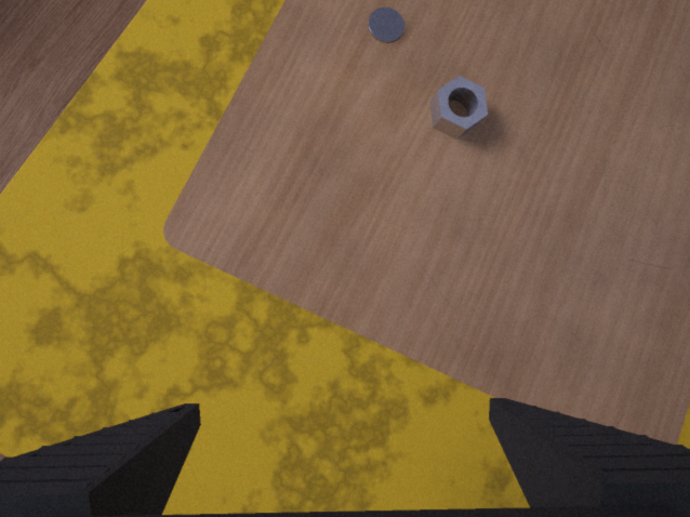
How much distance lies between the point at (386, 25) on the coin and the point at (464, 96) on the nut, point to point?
About 7.5 centimetres

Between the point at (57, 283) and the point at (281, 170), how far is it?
About 15.4 centimetres

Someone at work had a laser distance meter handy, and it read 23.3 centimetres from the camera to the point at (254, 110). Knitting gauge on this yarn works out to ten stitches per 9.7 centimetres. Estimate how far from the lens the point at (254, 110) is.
23.3 centimetres

